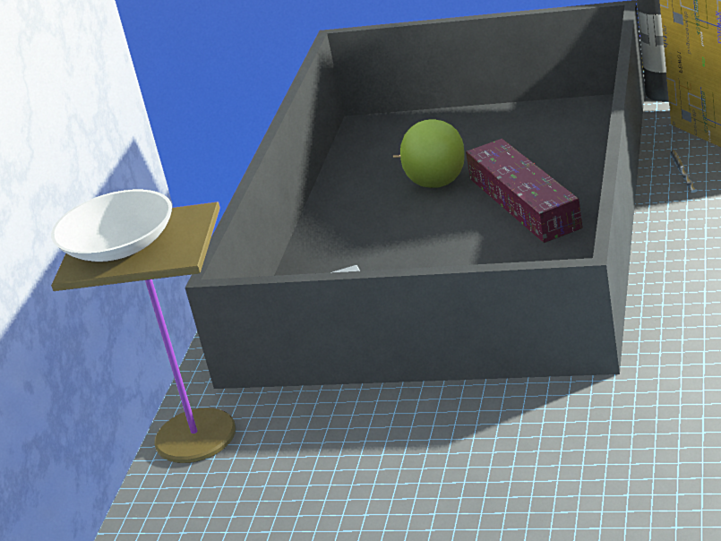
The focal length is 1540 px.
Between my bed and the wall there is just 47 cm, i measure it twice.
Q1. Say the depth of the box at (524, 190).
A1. about 167 cm

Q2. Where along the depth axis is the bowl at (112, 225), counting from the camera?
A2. about 138 cm

